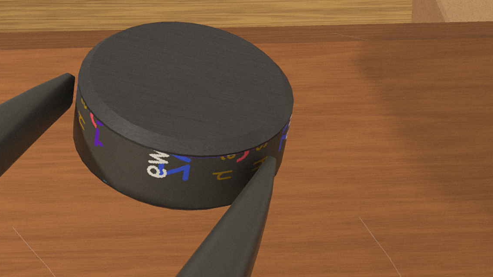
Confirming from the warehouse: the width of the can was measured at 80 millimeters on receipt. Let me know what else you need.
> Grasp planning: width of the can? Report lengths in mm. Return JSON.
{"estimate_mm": 80}
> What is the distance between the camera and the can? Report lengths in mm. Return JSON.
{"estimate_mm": 556}
